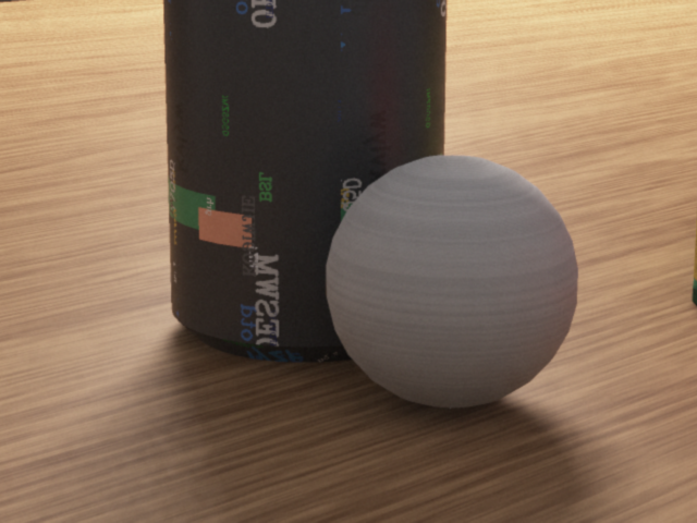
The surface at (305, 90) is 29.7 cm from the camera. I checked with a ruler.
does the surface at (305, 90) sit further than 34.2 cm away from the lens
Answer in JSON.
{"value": false}
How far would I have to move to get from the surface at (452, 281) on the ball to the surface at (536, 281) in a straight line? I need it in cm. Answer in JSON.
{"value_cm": 1.5}
